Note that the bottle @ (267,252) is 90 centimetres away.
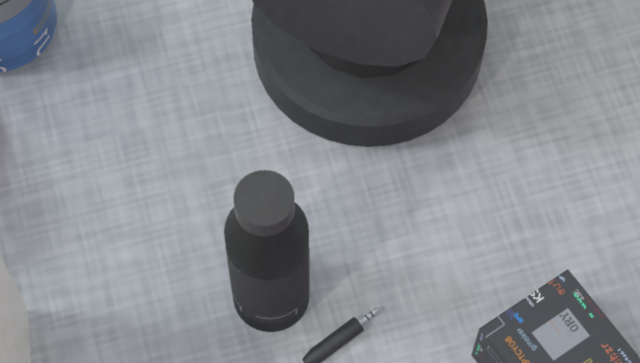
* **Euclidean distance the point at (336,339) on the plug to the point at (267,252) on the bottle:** 12 centimetres
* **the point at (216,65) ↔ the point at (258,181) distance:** 23 centimetres
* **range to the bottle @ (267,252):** 90 centimetres
